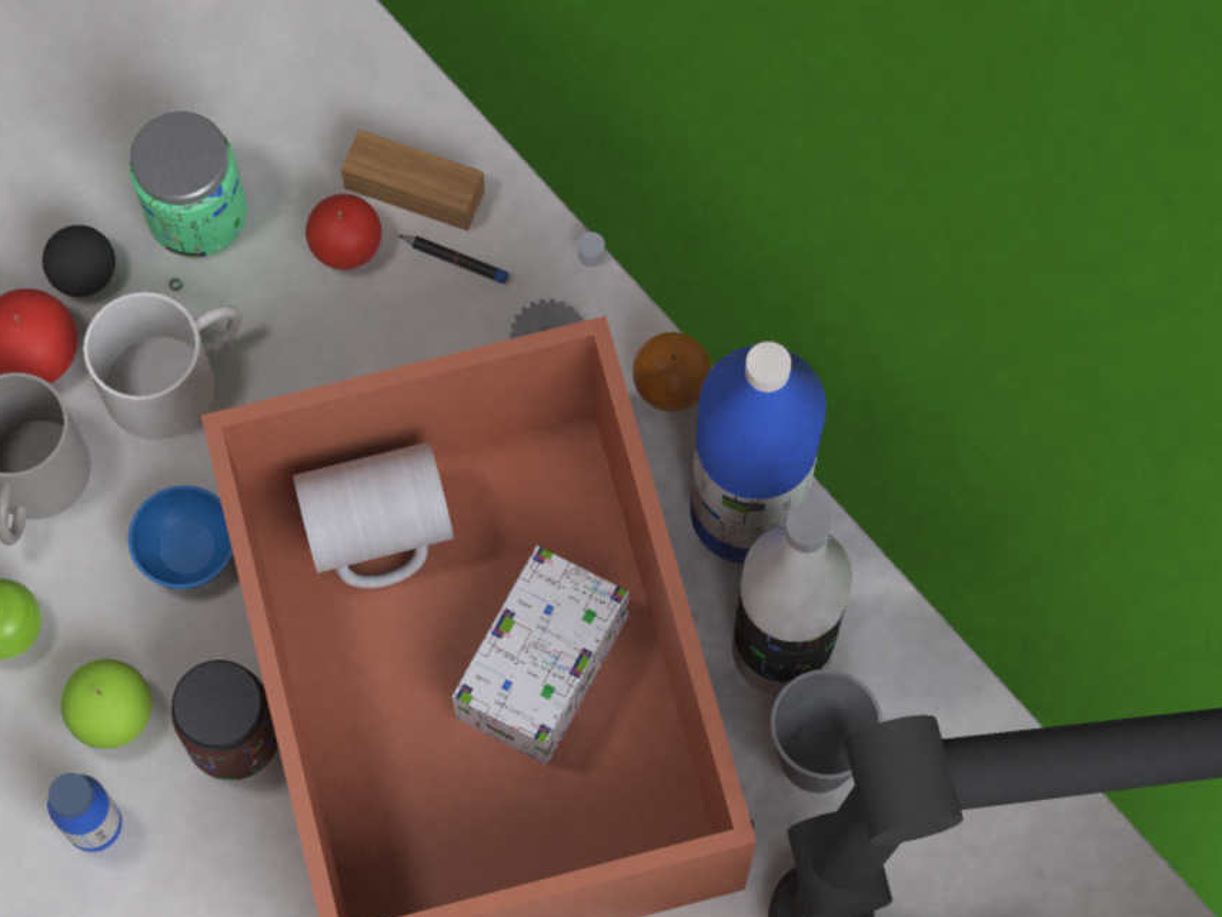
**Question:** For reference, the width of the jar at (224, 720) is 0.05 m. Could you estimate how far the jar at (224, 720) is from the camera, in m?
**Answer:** 1.52 m

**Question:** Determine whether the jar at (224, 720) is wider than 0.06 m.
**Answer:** no

